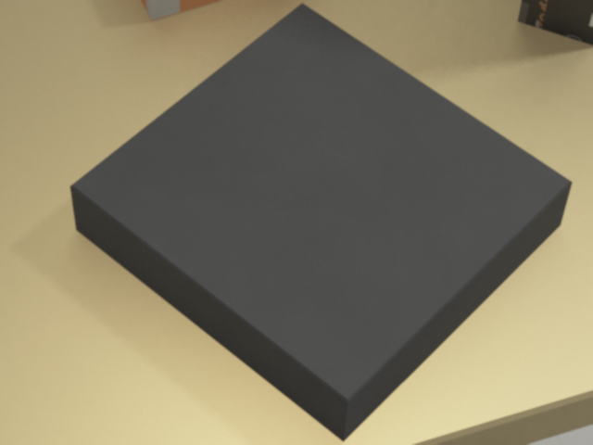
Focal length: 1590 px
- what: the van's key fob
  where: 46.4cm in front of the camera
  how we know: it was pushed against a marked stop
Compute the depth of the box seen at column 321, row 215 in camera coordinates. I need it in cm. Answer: 66.6cm
